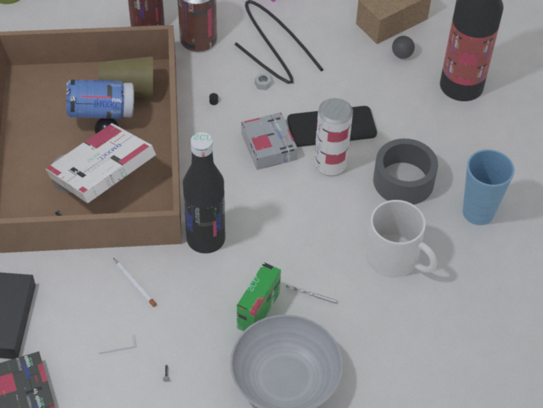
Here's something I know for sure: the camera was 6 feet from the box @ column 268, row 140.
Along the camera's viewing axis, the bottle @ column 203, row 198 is 5.3 feet out.
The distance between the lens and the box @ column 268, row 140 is 6 feet.
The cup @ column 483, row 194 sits 5.6 feet from the camera.
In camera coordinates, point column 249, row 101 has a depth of 6.3 feet.
